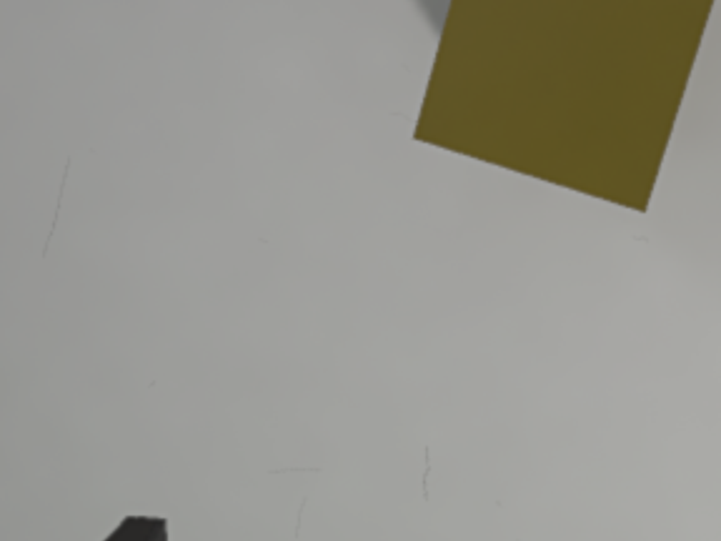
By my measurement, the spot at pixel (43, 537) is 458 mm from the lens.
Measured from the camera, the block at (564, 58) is 267 mm away.
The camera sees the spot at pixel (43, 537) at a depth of 458 mm.
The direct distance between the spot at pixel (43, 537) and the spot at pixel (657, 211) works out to 260 mm.
